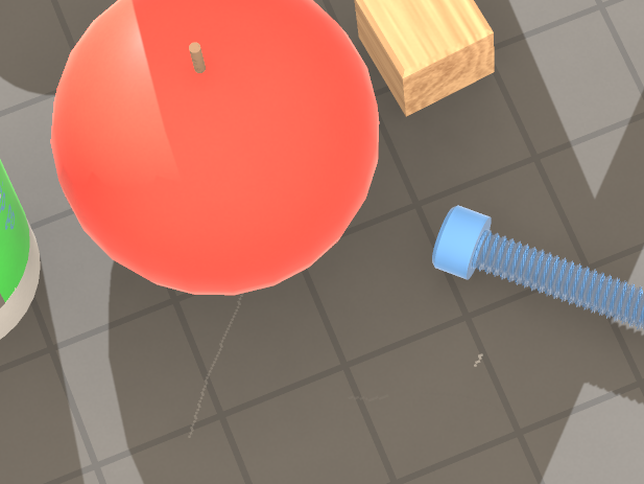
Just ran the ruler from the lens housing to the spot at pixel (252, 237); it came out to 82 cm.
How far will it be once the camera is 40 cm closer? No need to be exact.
42 cm.
